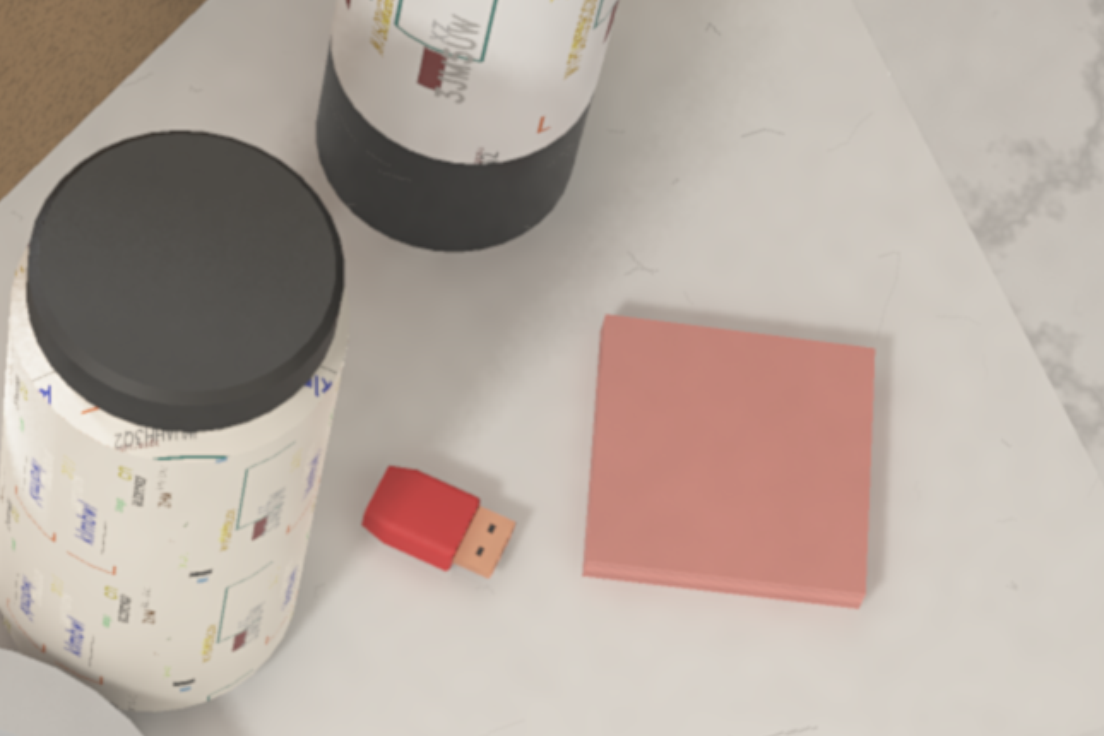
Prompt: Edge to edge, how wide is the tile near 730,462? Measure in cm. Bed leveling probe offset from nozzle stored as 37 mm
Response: 6.2 cm

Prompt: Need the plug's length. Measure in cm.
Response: 3 cm

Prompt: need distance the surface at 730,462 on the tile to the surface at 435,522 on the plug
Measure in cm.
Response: 6.8 cm

